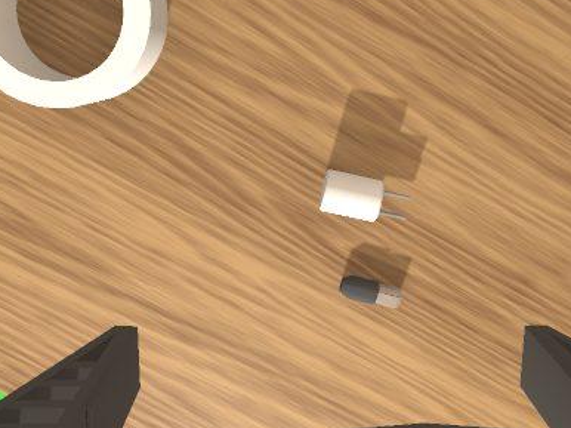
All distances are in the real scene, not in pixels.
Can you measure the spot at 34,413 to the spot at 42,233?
Approximately 13.4 in
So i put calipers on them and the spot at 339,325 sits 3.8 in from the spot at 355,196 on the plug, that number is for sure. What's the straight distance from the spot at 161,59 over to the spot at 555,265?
Approximately 11.1 in
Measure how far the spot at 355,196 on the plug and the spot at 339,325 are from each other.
3.8 in
